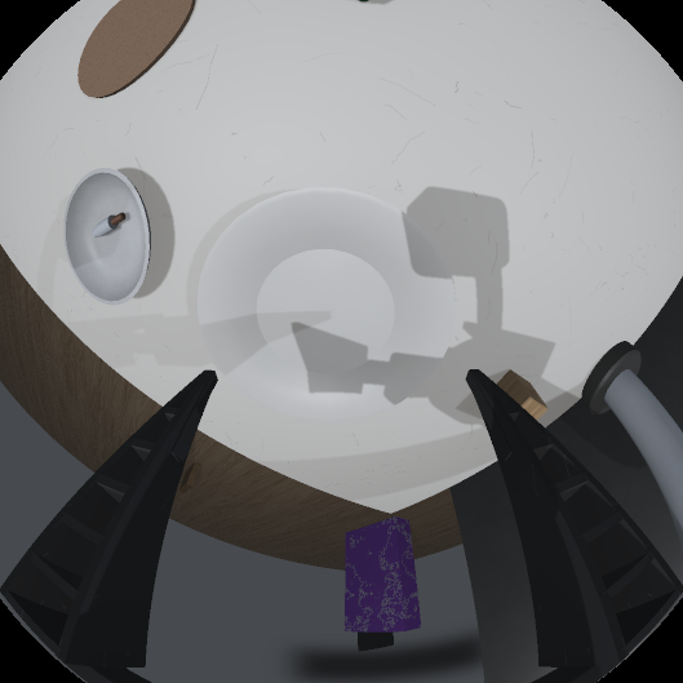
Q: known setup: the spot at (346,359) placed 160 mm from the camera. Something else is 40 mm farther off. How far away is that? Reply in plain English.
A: That comes to 200 mm.
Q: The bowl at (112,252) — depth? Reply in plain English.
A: 119 mm from the camera.
